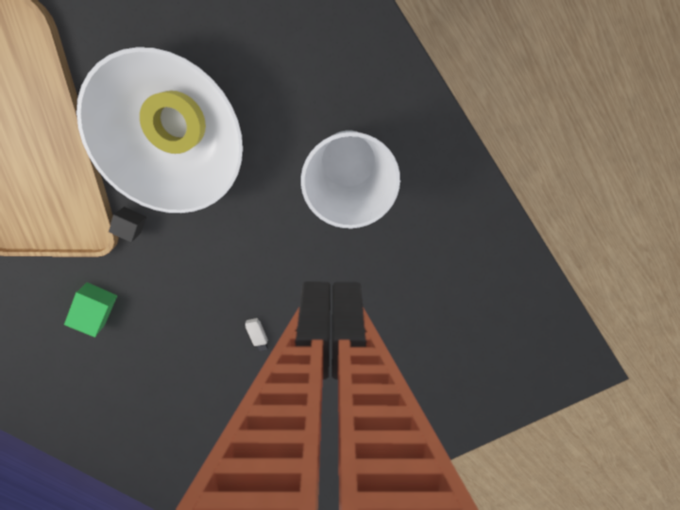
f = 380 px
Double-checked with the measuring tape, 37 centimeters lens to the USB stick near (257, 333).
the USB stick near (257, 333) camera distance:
37 centimeters
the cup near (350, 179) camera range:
30 centimeters
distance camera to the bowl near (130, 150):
28.2 centimeters
